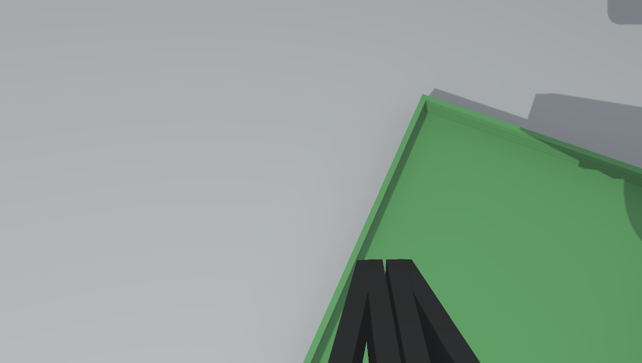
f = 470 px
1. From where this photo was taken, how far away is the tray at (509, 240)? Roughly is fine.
approximately 9 in
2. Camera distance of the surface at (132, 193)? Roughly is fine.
approximately 10 in
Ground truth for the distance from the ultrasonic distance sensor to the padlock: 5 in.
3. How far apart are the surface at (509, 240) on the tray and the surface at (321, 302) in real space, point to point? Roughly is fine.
approximately 4 in
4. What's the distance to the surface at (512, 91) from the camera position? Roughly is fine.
approximately 10 in
